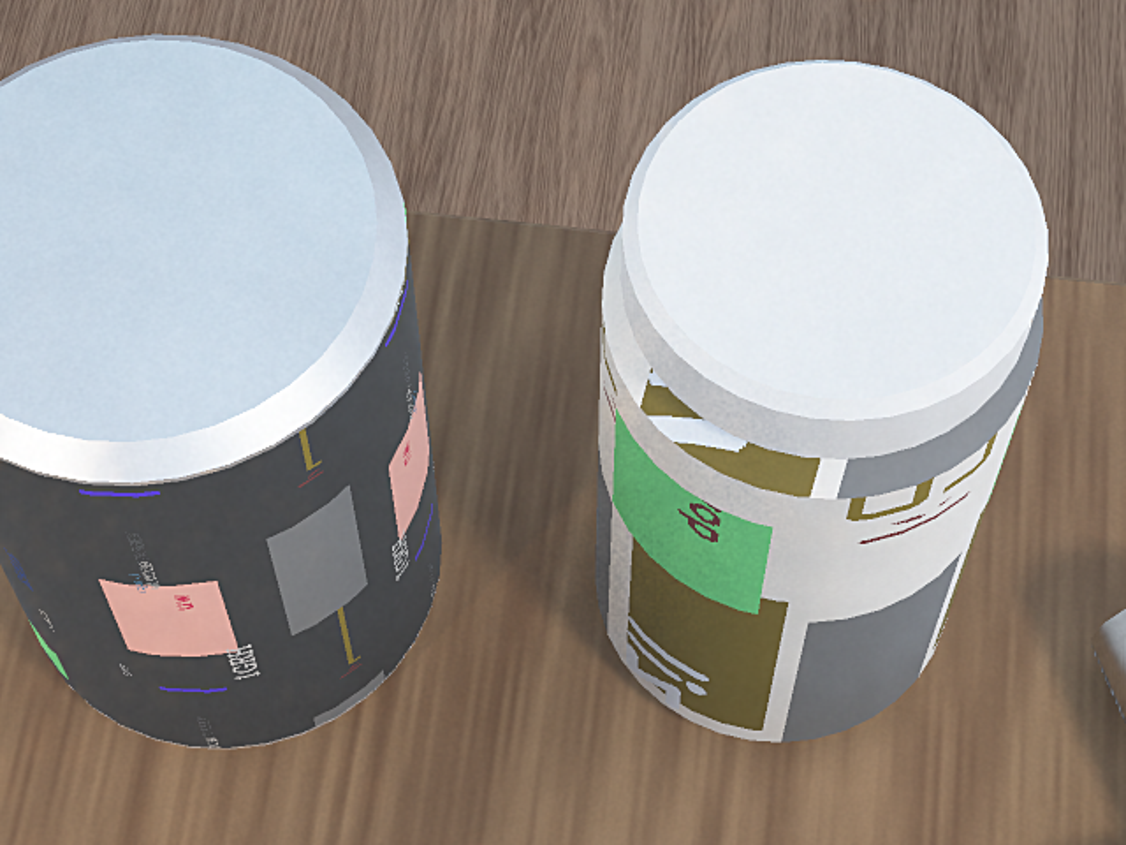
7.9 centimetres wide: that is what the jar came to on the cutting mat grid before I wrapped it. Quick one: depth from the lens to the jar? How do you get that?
Physical size ≈ 7.9 cm (as stated)
Opposite edges: (601, 386), (1017, 416)
Size in the image = sqrt((1017 - 601)^2 + (416 - 386)^2) = 417 px
Focal length ≈ 2380 px
Distance = focal length * physical size / size in the image = 2380 * 7.9 / 417 = 45.1 cm
